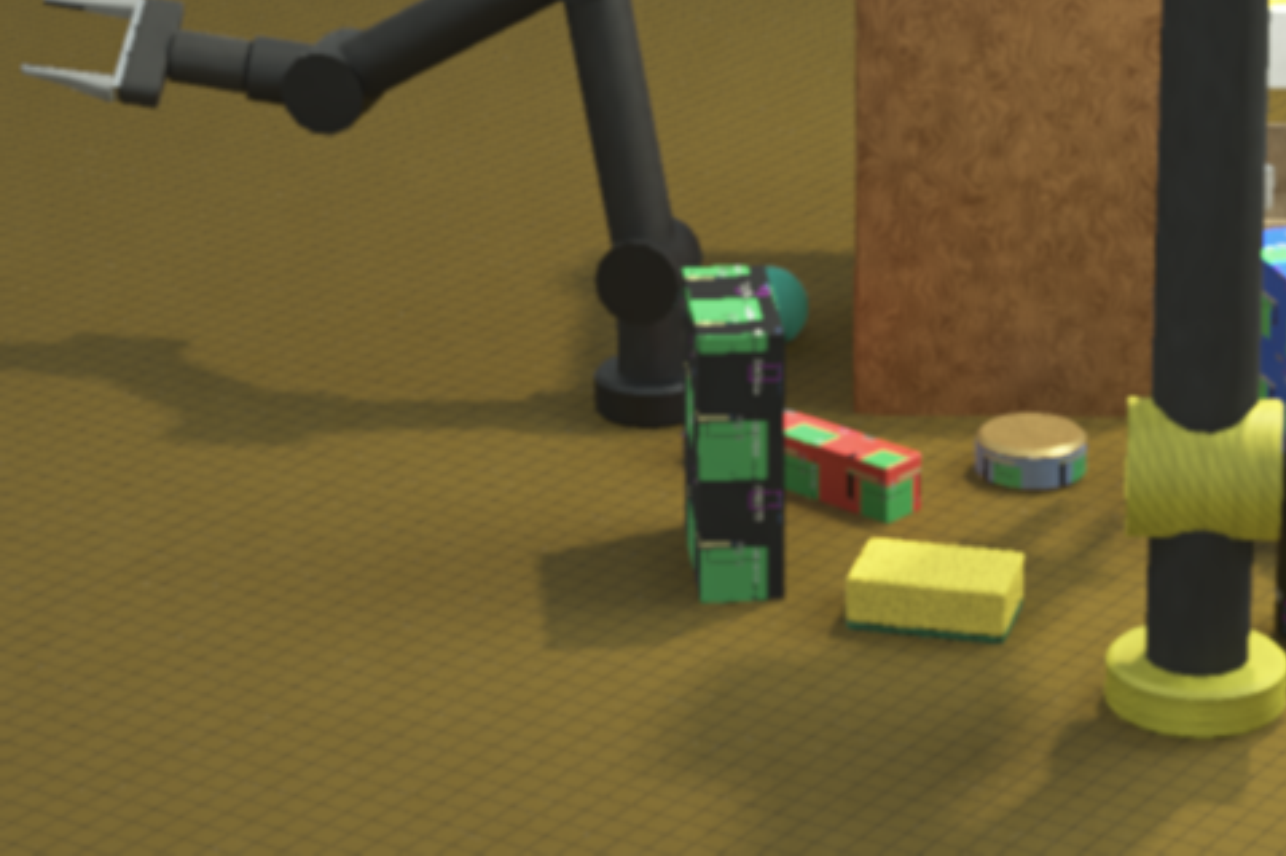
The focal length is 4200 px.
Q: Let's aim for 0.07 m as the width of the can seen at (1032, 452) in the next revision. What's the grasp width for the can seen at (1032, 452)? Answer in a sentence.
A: The true width of the can seen at (1032, 452) is 0.08 m.
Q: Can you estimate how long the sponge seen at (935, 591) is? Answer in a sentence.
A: The span of the sponge seen at (935, 591) along its longest direction is 0.12 m.
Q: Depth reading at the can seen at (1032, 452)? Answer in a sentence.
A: The depth at the can seen at (1032, 452) is 3.2 m.
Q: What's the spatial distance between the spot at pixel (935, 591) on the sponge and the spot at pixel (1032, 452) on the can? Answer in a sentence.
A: Taking depth into account, the spot at pixel (935, 591) on the sponge and the spot at pixel (1032, 452) on the can are 0.28 m apart.
